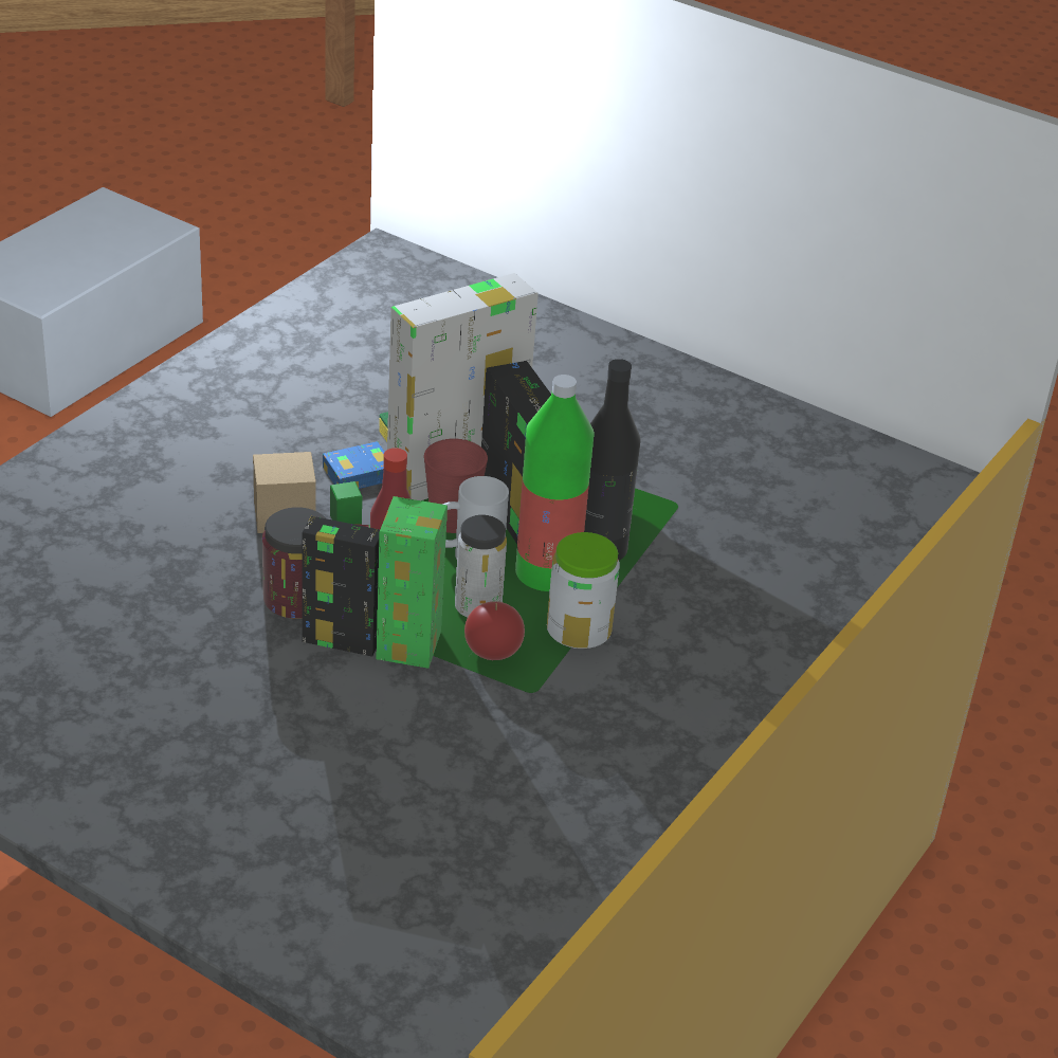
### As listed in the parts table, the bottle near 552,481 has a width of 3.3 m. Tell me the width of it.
About 0.09 m, going by the photo. Is 3.3 m a typo?

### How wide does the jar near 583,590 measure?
roughly 0.08 m

